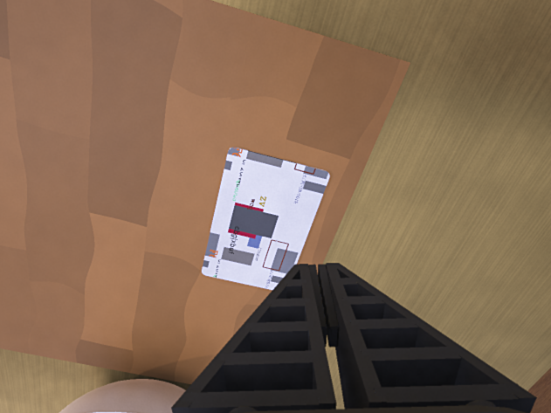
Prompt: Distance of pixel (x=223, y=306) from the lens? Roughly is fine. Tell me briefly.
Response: Maybe 24 centimetres.

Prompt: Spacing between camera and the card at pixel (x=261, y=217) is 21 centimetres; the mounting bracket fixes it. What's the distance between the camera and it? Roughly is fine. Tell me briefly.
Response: Based on your figure, 21 centimetres.

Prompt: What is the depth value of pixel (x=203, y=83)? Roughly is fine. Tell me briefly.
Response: 17 centimetres from the camera.

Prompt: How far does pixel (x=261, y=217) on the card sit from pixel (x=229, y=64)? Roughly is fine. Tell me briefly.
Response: 8 centimetres

